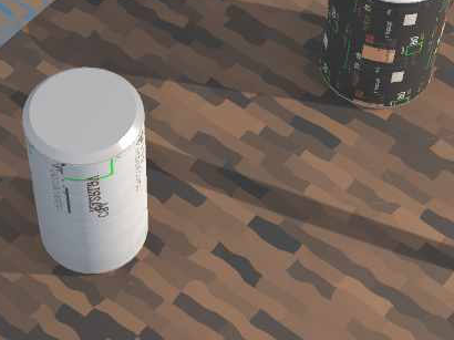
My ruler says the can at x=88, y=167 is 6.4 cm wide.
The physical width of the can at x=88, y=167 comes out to 6.4 cm.
